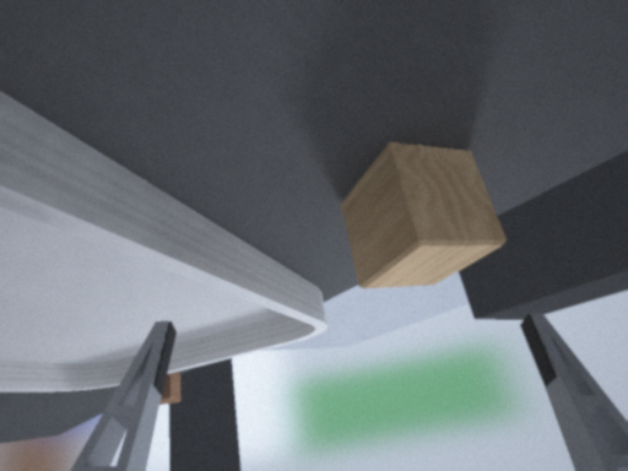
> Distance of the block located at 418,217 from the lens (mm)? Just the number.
105
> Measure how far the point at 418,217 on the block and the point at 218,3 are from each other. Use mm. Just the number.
66
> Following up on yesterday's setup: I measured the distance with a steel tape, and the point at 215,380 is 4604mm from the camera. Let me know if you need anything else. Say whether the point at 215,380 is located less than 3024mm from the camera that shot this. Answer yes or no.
No.
